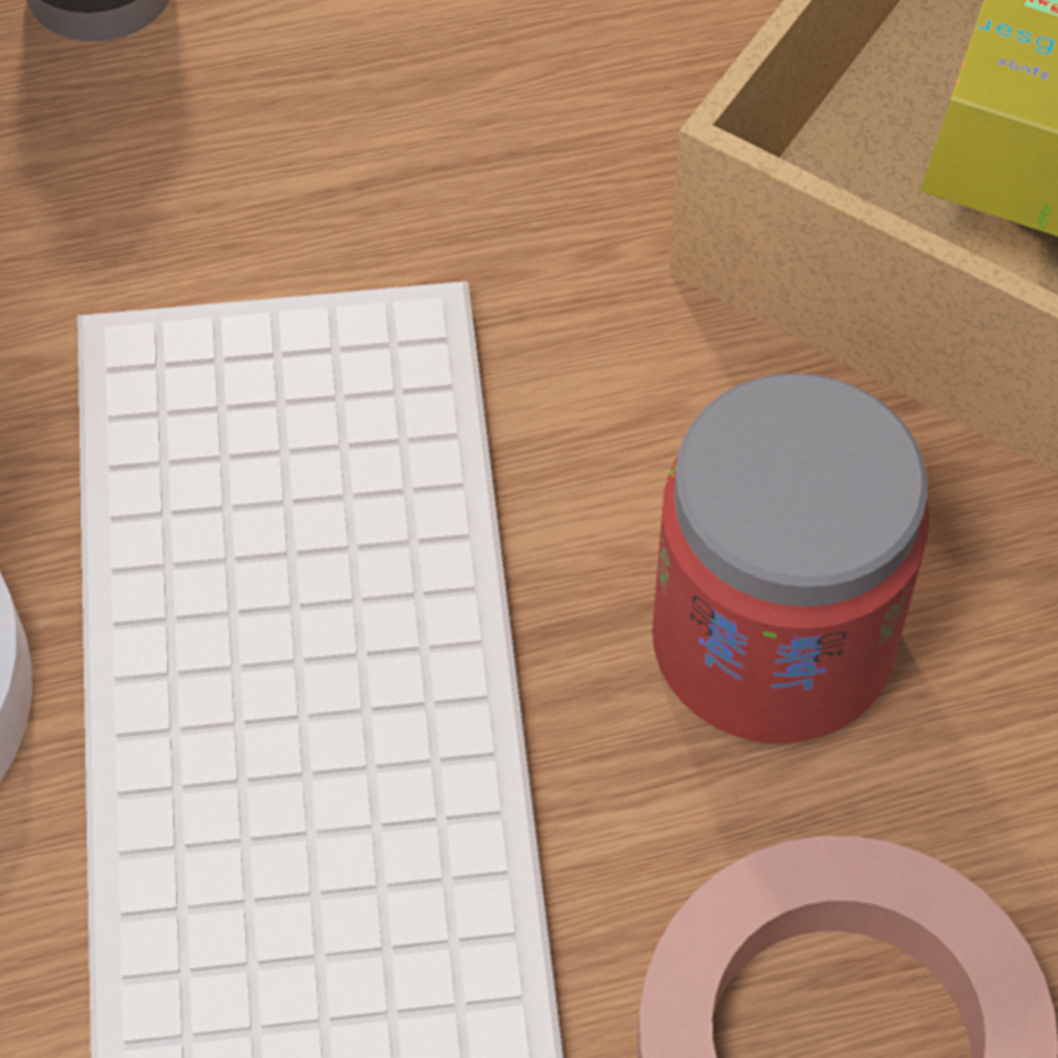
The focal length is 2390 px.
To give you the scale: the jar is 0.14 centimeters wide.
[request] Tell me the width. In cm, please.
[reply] Roughly 7.3 centimeters. The 0.14 centimeters figure must have the wrong number or unit.
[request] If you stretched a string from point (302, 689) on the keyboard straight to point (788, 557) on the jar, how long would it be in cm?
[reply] approx 16.4 centimeters
